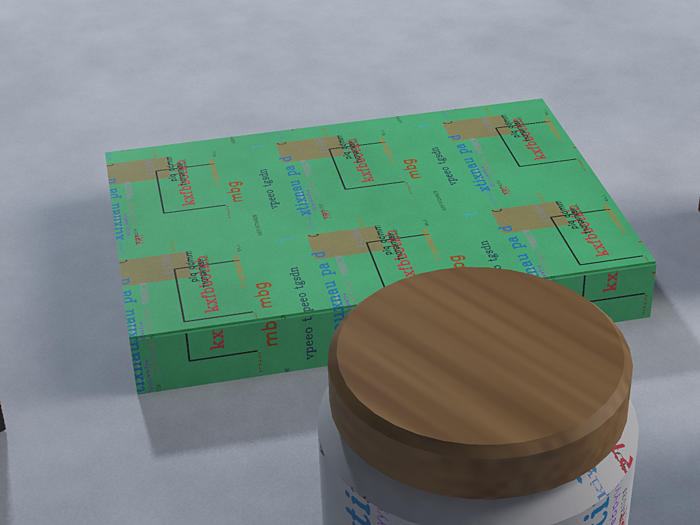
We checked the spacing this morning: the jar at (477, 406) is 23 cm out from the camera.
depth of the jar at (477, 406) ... 23 cm
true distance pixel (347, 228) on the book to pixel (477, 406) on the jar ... 19 cm
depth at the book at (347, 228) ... 41 cm
